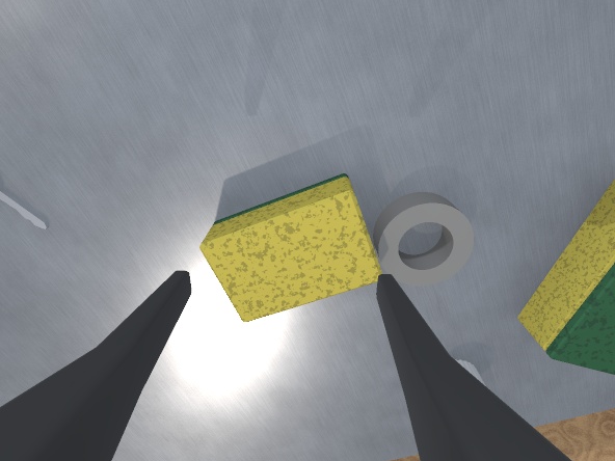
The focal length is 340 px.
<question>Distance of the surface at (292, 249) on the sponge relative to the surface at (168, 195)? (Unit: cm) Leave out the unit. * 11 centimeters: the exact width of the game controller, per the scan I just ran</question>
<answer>9</answer>
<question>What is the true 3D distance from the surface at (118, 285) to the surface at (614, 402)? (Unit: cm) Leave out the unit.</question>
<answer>40</answer>
